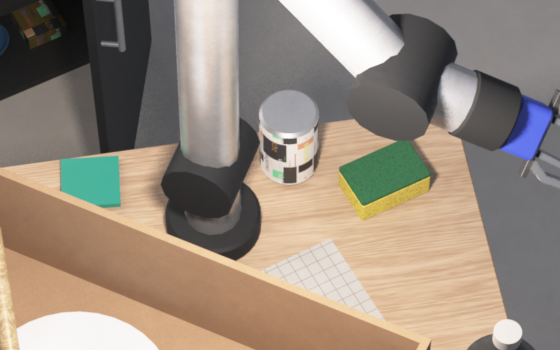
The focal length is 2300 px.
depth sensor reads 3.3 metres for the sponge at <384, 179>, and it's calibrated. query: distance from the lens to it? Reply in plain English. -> The stated value is 3.3 metres.
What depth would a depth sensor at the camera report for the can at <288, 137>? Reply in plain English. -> 3.25 metres from the camera.
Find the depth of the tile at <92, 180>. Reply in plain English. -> 3.34 metres.
